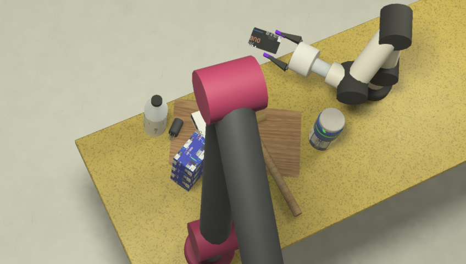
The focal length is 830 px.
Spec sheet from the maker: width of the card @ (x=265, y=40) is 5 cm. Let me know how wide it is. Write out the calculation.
Physical span = 5.0 cm (as stated)
There's nothing to calculate: the width is 5.0 cm.
